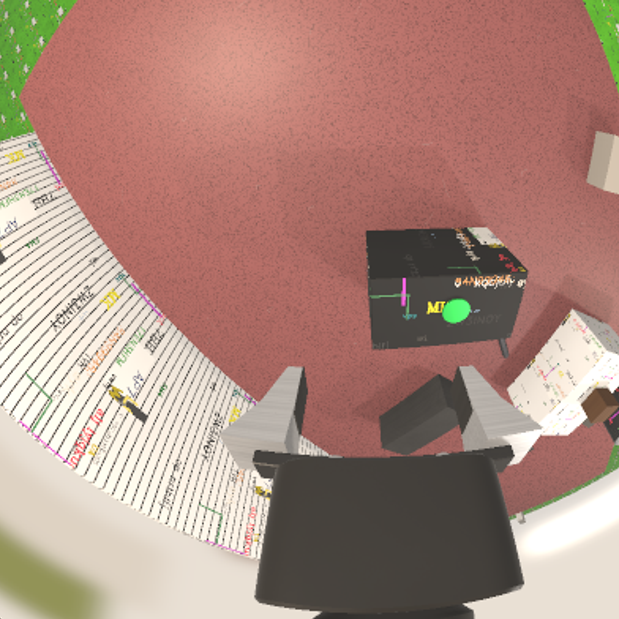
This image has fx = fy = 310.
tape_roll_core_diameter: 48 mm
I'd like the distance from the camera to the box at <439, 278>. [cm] 19.4 centimetres.
